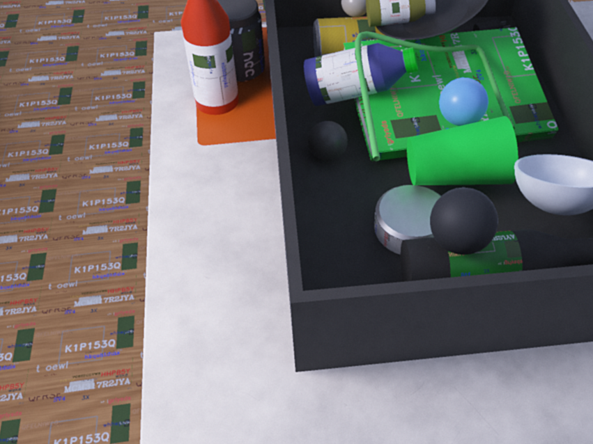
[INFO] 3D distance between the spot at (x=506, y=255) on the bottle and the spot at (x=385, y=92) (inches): 11.3
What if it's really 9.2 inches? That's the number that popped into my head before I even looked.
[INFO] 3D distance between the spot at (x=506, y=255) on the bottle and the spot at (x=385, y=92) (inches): 11.3
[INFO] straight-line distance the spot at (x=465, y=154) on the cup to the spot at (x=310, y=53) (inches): 14.1
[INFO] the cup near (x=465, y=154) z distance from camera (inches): 29.6
